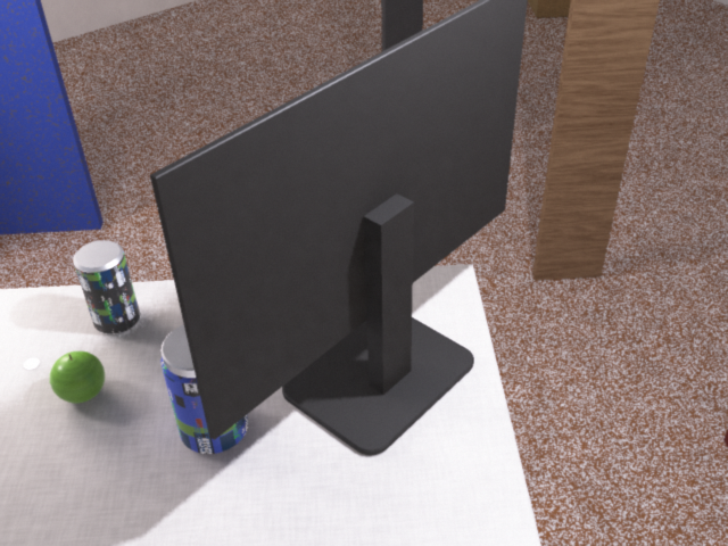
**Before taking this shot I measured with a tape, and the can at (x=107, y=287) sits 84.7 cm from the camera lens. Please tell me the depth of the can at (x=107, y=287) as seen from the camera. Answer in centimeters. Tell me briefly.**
The can at (x=107, y=287) is at a depth of 84.7 cm.

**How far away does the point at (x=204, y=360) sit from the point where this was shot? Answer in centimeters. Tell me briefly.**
Relative to the camera, the point at (x=204, y=360) sits at a depth of 60.7 cm.

